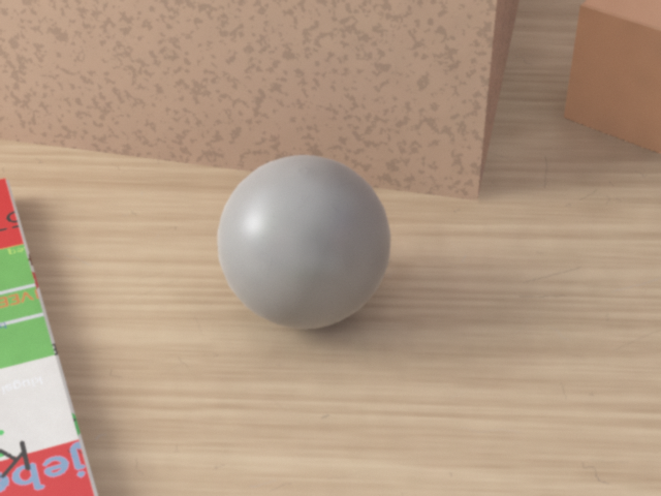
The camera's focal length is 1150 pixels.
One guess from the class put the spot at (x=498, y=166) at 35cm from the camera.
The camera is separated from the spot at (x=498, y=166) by 45.7cm.
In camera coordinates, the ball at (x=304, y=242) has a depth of 34.7cm.
